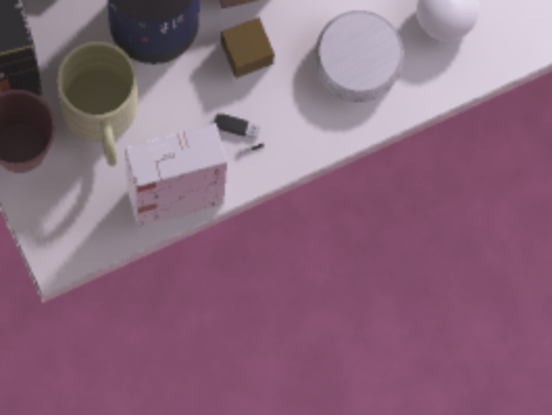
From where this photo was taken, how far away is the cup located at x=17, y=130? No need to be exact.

around 3 m

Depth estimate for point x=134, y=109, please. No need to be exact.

around 3 m

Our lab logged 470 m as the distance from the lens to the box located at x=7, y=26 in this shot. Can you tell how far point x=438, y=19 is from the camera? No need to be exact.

around 3 m

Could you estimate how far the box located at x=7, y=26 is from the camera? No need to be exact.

470 m can't be right. It looks like about 2.8 m.

